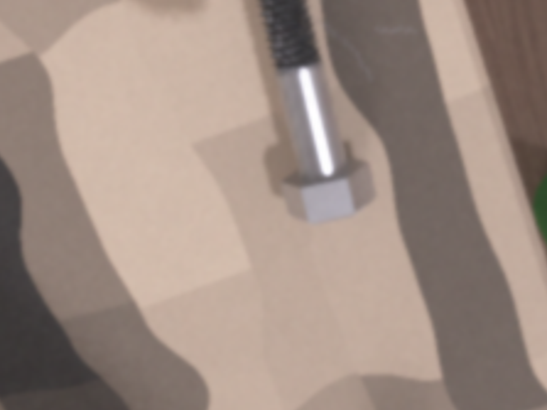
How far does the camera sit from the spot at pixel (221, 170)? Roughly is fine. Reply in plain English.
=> I'd say 24 cm.
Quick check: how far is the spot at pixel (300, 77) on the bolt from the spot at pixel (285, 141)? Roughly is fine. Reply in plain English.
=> That's roughly 2 cm.
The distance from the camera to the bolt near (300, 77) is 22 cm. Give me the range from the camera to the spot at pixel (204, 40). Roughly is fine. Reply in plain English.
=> It's 23 cm away.
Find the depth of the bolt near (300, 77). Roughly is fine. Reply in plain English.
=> It's 22 cm.
